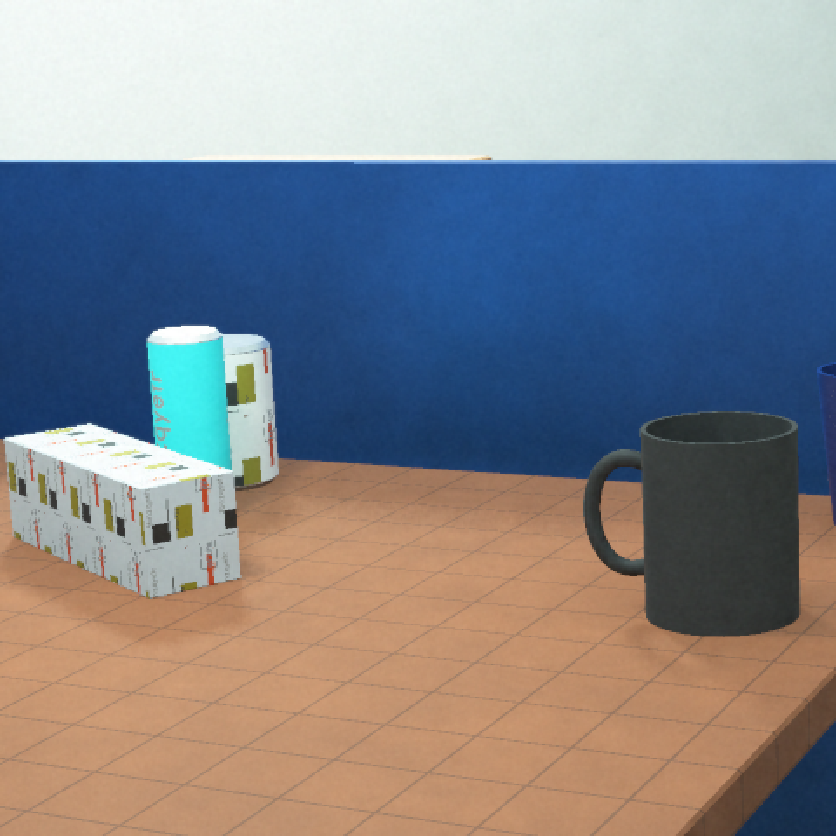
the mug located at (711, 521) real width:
12.7cm.
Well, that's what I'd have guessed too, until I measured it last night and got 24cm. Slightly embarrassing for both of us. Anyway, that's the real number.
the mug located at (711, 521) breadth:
24cm.
